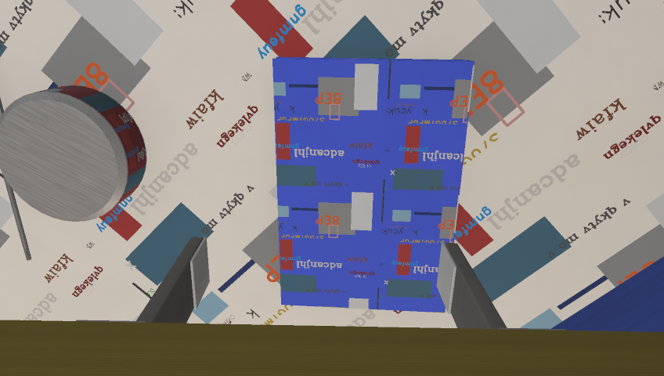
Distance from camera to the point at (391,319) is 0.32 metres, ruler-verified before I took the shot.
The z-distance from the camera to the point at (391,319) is 0.32 metres.
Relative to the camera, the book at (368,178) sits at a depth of 0.272 metres.
